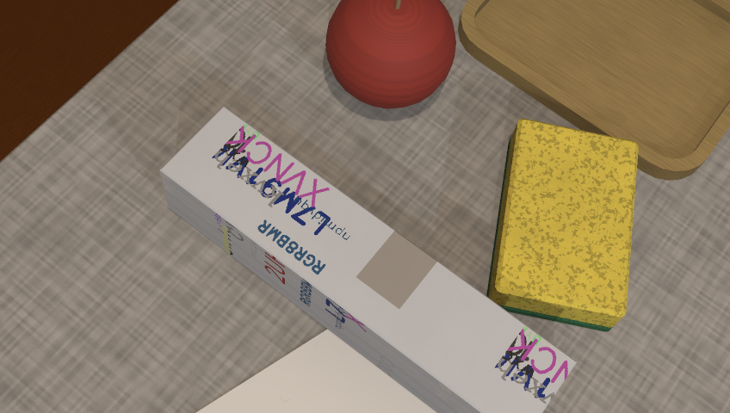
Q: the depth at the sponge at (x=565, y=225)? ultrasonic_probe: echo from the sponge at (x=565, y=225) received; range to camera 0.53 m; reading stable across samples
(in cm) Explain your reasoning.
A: Depth ≈ 53.0 cm (given)
No estimate is needed, so the answer is 53.0 cm.
